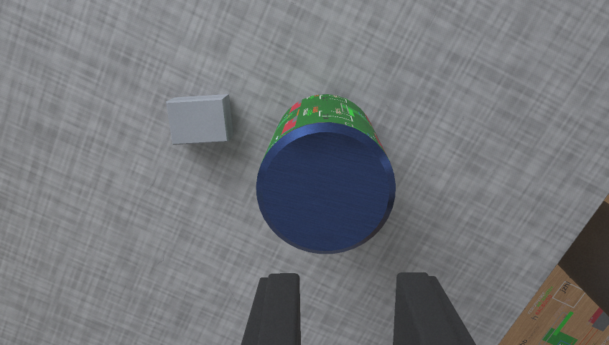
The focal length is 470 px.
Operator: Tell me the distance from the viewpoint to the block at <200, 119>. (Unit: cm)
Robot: 32.4 centimetres.
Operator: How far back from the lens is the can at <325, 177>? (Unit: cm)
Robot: 24 centimetres.
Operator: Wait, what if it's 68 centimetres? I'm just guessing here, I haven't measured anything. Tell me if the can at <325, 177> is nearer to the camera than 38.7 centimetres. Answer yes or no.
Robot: Yes.
